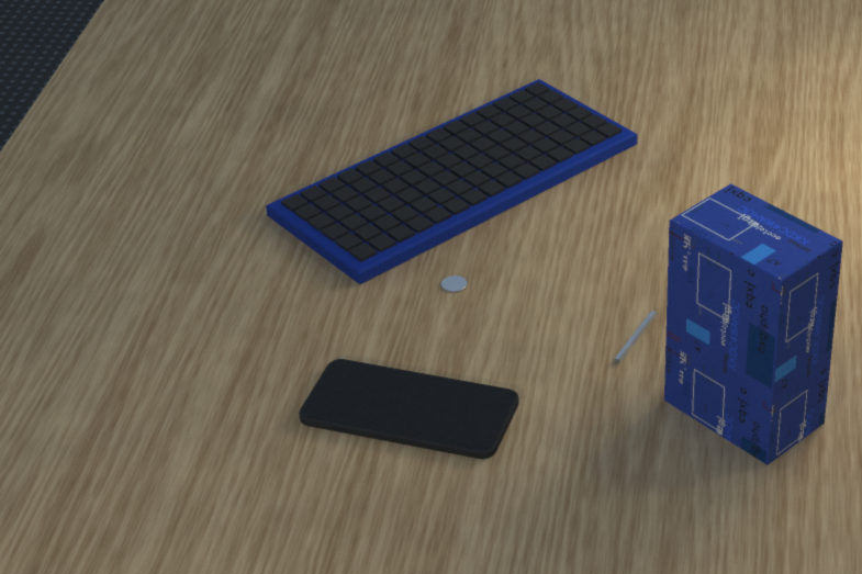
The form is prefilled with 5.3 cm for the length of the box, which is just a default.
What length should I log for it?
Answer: around 17.3 cm
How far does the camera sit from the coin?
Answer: around 137.1 cm
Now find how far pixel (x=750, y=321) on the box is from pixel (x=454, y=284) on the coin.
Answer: around 30.6 cm
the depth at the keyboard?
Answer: around 146.3 cm
